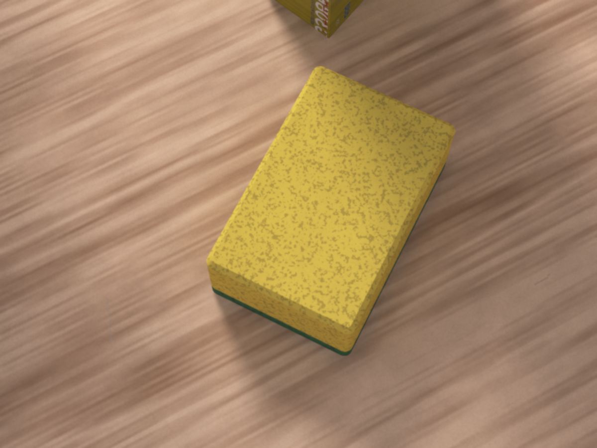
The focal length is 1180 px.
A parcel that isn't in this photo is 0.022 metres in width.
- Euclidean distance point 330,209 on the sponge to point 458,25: 0.124 metres
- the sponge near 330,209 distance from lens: 0.457 metres
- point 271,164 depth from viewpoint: 0.464 metres
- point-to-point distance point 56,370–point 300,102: 0.145 metres
